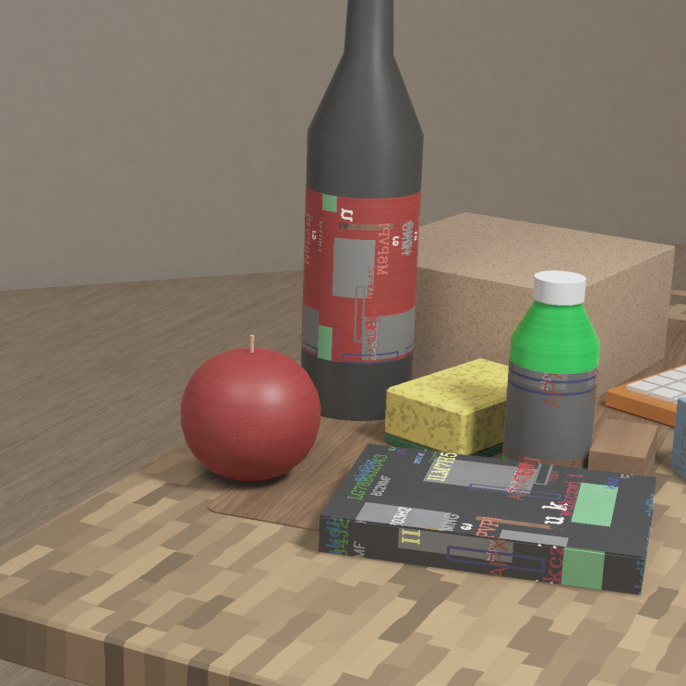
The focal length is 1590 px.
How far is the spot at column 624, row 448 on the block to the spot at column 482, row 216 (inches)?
14.4 inches

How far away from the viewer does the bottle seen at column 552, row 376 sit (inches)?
36.3 inches

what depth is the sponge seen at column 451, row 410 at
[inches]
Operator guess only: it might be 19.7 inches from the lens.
38.3 inches

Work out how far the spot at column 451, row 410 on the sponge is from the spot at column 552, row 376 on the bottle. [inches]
3.1 inches

